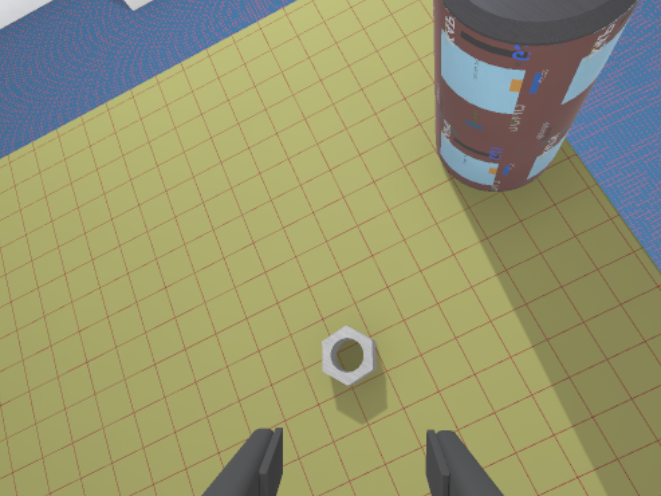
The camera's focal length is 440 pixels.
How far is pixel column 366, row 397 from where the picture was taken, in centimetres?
Around 22.6 cm.
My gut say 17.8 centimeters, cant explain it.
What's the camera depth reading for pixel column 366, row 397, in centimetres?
It's 22.6 cm away.
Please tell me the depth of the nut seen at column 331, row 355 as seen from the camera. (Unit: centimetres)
Depth: 22.5 cm.
